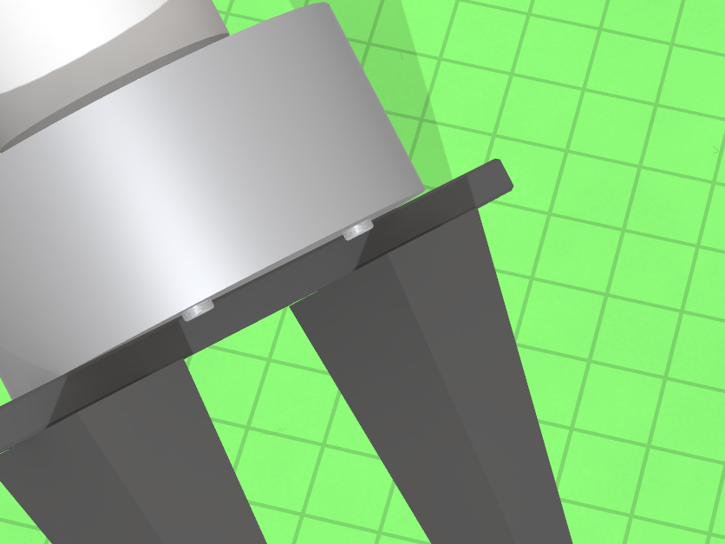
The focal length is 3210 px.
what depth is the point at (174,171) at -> approx. 465 mm
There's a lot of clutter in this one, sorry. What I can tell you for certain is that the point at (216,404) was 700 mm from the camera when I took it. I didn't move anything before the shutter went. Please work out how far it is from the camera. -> 700 mm
